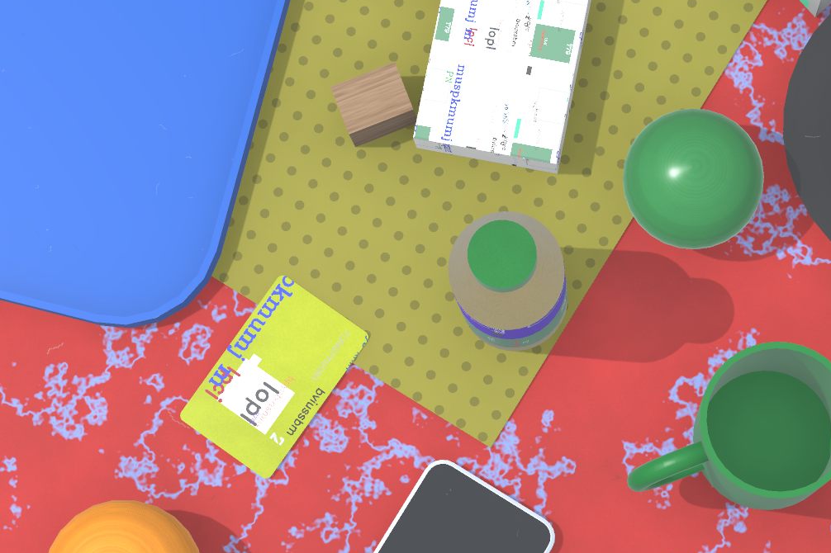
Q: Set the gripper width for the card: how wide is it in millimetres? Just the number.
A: 53
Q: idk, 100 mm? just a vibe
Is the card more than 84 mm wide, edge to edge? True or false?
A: false
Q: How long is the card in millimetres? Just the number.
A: 86
